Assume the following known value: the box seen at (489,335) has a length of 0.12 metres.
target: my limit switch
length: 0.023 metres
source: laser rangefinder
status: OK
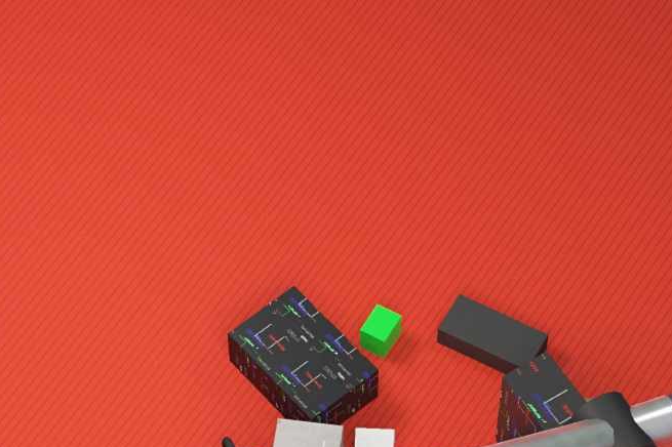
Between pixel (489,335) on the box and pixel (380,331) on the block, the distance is 0.13 metres.
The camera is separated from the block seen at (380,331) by 3.1 metres.
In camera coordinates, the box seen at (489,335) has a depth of 3.1 metres.
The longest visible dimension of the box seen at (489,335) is 0.12 metres.
